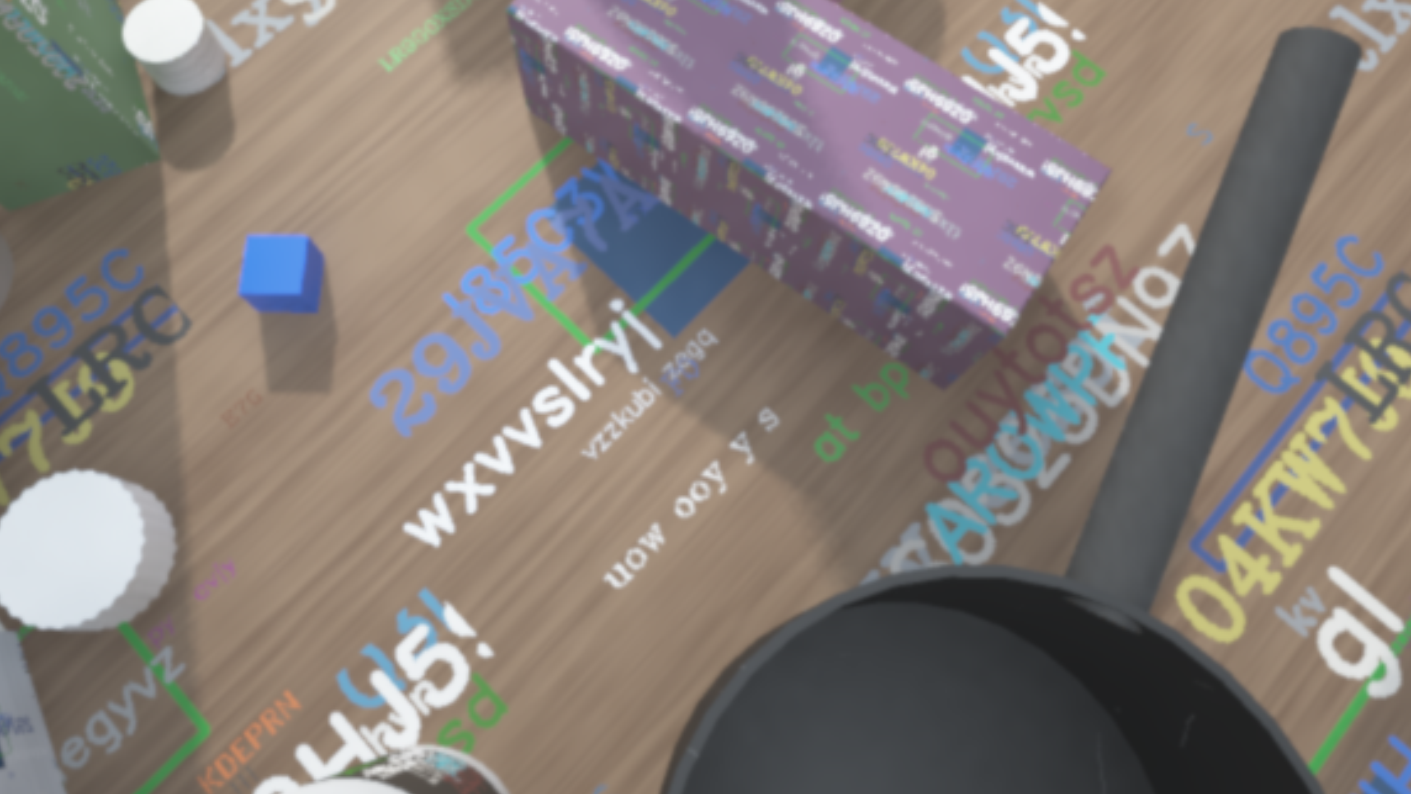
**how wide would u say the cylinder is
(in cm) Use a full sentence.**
The cylinder has a width of 2.9 centimetres.

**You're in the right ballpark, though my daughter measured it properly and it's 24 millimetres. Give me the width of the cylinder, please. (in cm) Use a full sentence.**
For the cylinder, the width is 2.4 centimetres.

